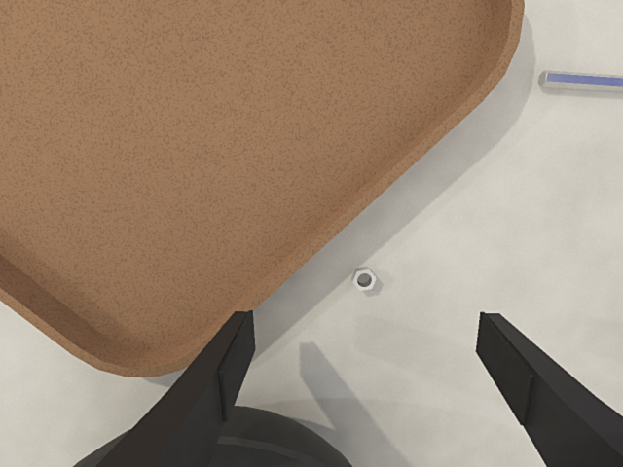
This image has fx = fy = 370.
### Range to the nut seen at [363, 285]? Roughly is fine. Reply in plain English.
Looks like 17 cm.

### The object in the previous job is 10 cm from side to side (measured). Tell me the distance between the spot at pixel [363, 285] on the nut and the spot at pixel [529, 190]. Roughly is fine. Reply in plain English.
About 9 cm apart.

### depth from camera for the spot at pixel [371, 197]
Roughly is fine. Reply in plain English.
The spot at pixel [371, 197] sits about 15 cm away.

